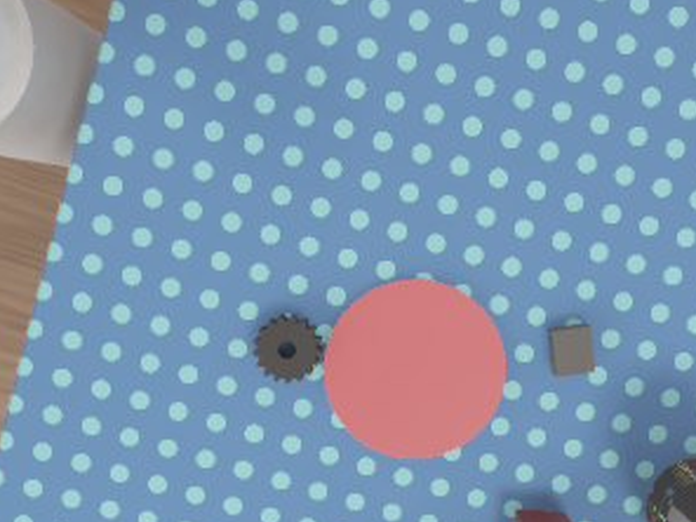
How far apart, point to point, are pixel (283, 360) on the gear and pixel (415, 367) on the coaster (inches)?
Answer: That's roughly 2.6 in.
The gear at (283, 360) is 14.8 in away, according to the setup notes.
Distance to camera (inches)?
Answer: The answer is 14.8 in.
